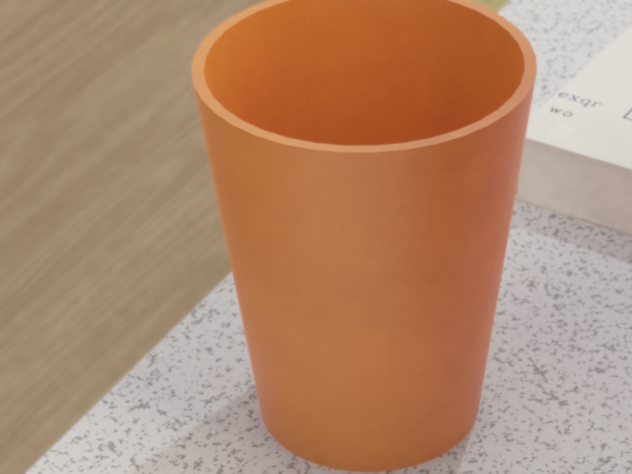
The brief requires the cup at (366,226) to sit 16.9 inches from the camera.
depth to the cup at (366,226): 20.8 inches
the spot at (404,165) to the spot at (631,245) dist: 6.7 inches
